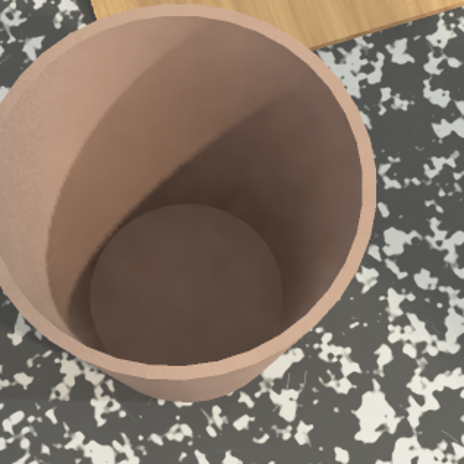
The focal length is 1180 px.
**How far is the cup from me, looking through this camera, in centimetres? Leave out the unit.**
34.1

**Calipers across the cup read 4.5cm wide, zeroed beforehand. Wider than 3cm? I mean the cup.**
Yes

